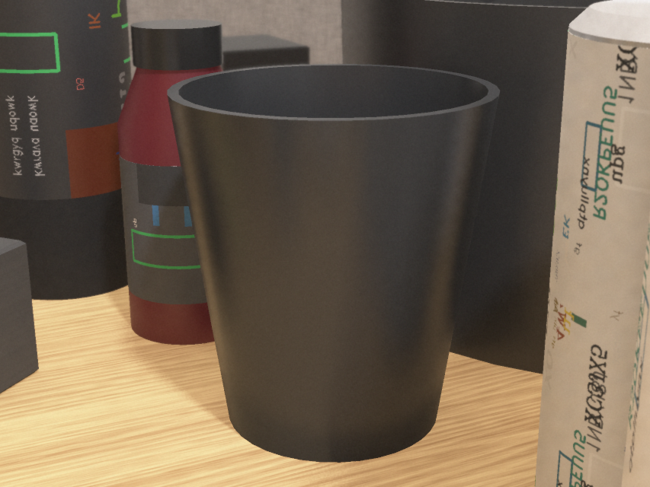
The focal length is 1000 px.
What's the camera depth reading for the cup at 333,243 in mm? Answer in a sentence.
The cup at 333,243 has a depth from the camera of 242 mm.
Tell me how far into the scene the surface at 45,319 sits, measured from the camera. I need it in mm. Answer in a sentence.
The surface at 45,319 sits 365 mm from the camera.
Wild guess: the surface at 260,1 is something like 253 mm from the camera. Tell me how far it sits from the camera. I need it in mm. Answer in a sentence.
The surface at 260,1 has a depth from the camera of 4024 mm.
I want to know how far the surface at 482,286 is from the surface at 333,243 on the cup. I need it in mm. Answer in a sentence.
The straight-line distance between the surface at 333,243 on the cup and the surface at 482,286 is 96 mm.
